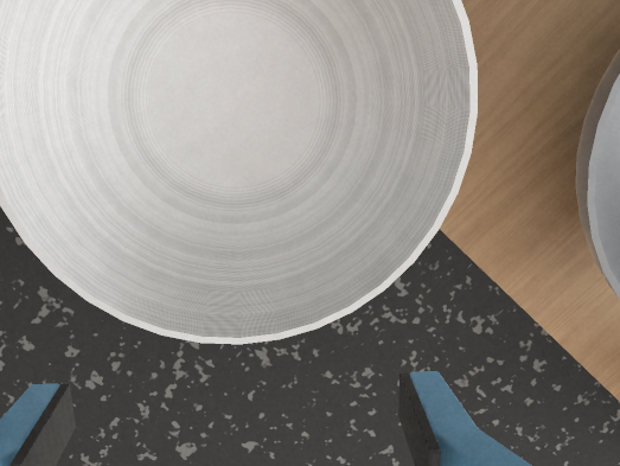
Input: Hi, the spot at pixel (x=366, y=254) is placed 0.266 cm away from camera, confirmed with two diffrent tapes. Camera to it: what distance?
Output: Roughly 0.266 meters. The 0.266 cm figure must have the wrong number or unit.
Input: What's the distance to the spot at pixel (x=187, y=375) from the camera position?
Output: 0.321 meters
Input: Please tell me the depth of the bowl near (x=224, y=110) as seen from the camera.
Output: 0.279 meters
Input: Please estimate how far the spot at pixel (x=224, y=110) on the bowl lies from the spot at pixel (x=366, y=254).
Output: 0.092 meters
